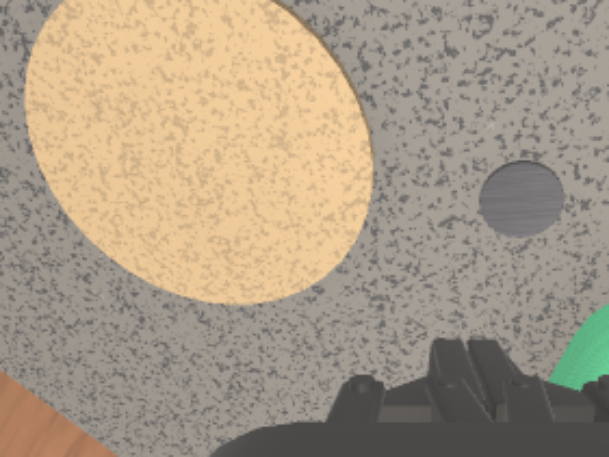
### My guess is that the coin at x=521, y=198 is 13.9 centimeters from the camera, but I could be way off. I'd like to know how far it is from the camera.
16.4 centimeters

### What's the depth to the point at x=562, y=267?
17.3 centimeters

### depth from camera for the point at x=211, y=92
16.9 centimeters

